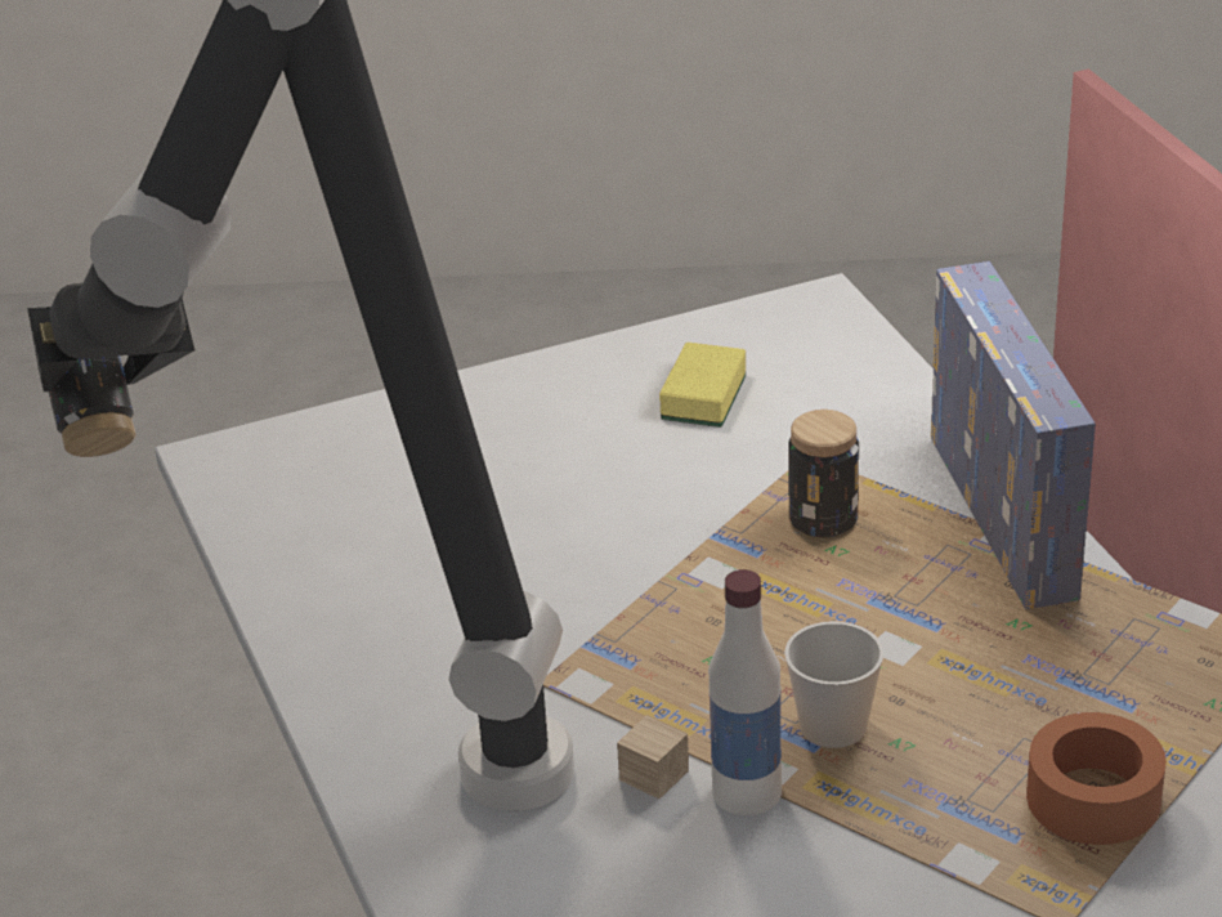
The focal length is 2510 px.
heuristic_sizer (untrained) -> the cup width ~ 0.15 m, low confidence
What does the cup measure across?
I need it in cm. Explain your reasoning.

Depth ≈ 216.7 cm
Opposite edges: (792, 685), (876, 685)
Span in the image = 876 − 792 = 84 px
Physical span = depth × span in the image ÷ focal length = 216.7 × 84 ÷ 2510 = 7.3 cm
